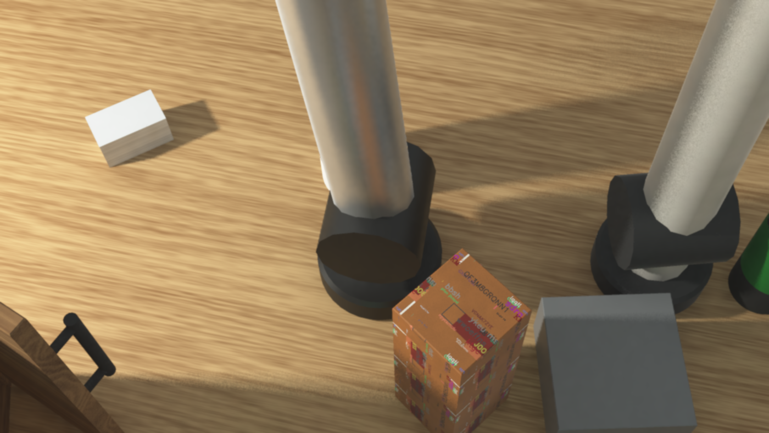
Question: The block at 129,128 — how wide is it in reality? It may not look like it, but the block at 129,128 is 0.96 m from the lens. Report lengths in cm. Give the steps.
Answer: Distance from the camera: about 96.0 cm (given)
Edge pixels: (97, 142), (162, 113)
Size in the image = sqrt((162 - 97)^2 + (142 - 113)^2) = 71 px
Focal length: about 940 px
True size = distance from the camera * size in the image / focal length = 96.0 * 71 / 940 = 7.3 cm
